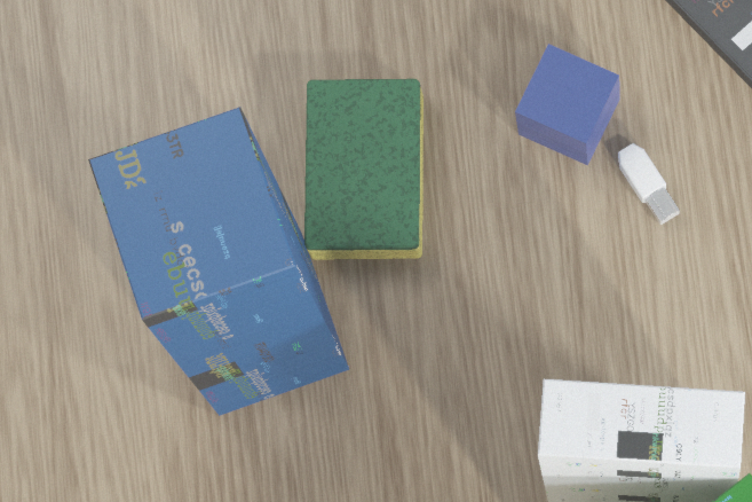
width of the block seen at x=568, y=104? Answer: 5 centimeters
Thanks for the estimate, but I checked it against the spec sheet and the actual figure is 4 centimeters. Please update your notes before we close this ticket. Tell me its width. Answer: 4 centimeters
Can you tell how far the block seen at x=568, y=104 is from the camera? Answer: 121 centimeters
